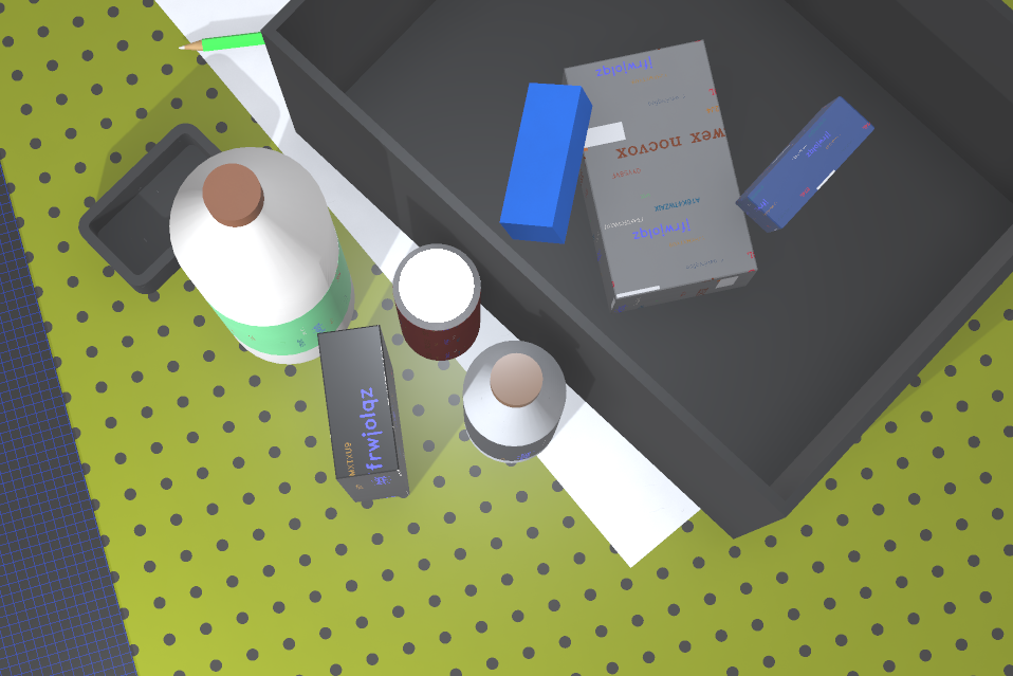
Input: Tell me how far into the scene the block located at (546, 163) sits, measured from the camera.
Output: The camera is 1228 millimeters from the block located at (546, 163).
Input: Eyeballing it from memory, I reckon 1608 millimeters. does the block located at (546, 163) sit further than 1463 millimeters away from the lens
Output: no
